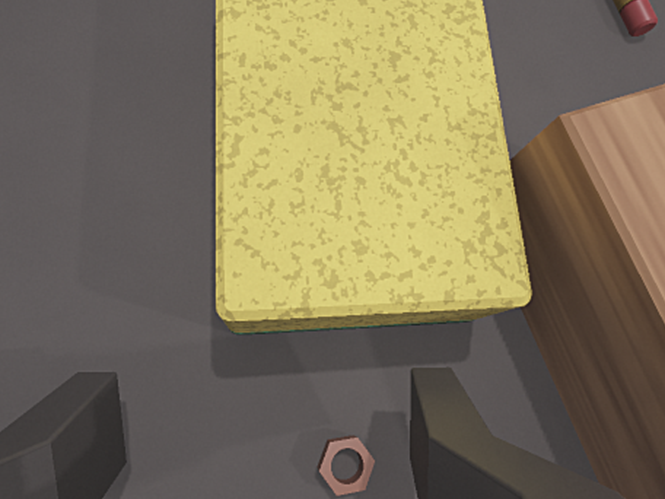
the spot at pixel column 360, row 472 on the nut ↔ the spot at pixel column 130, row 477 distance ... 6 cm
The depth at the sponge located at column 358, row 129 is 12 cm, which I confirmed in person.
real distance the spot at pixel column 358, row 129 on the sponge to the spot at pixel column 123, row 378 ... 9 cm
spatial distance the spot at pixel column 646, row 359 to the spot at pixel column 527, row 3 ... 14 cm
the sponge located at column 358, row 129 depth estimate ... 12 cm
